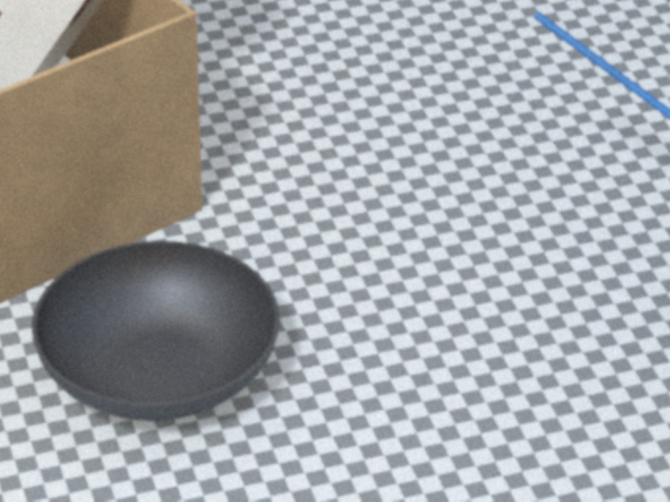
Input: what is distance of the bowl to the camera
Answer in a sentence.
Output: I'd say 1.61 m.
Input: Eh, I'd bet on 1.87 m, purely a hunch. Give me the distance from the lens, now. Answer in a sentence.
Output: Its depth is about 1.61 m.
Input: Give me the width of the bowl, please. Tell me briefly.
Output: About 0.16 m across.
